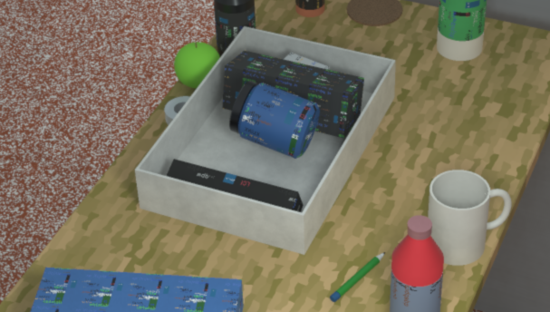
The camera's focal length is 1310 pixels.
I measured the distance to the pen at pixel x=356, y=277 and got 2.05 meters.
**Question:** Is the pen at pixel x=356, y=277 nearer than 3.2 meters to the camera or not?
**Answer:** Yes.

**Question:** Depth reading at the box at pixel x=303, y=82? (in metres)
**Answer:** Approximately 2.28 meters.

